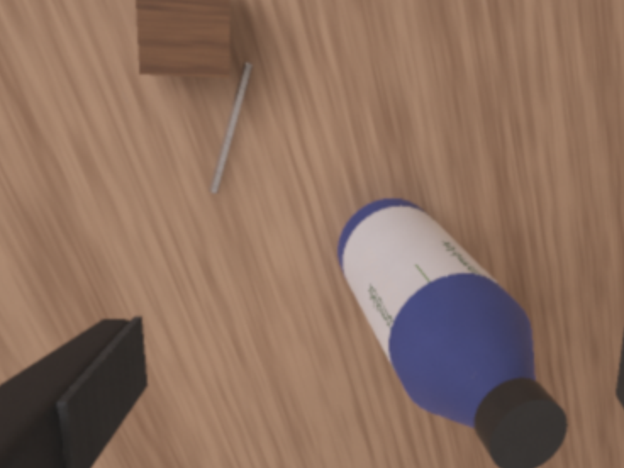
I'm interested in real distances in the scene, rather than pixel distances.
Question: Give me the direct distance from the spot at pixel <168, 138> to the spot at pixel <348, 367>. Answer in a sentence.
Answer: Going straight from the spot at pixel <168, 138> to the spot at pixel <348, 367> covers 17.5 centimetres.

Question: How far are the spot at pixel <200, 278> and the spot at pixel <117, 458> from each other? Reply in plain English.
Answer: Straight-line distance, the spot at pixel <200, 278> to the spot at pixel <117, 458>: 12 centimetres.

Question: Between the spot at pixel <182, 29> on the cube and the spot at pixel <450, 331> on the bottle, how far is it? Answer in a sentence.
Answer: Taking depth into account, the spot at pixel <450, 331> on the bottle and the spot at pixel <182, 29> on the cube are 16.7 centimetres apart.

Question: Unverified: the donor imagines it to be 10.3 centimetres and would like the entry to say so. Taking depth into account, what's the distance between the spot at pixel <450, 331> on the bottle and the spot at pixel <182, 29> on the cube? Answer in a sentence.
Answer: The Euclidean distance from the spot at pixel <450, 331> on the bottle to the spot at pixel <182, 29> on the cube measures 16.7 centimetres.

